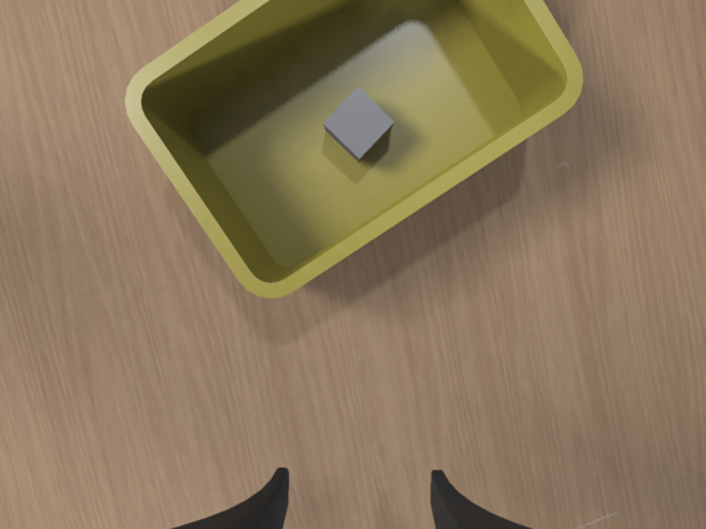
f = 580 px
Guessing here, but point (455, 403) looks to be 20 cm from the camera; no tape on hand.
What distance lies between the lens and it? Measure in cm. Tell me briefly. Roughly 25.3 cm.
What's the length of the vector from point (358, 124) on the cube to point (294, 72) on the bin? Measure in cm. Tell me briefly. Approximately 4 cm.
